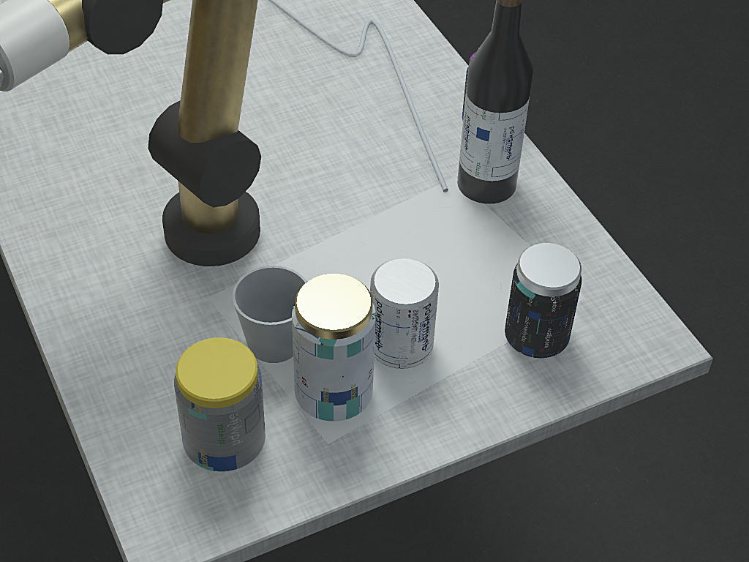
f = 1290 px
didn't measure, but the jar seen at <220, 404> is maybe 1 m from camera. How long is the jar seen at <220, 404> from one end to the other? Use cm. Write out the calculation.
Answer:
Distance ~ 132.0 cm
Opposite edges: (214, 338), (224, 470)
Apparent size = sqrt((224 - 214)**2 + (470 - 338)**2) = 132 px
Real size = distance * apparent size / focal length = 132.0 * 132 / 1290 = 13.5 cm
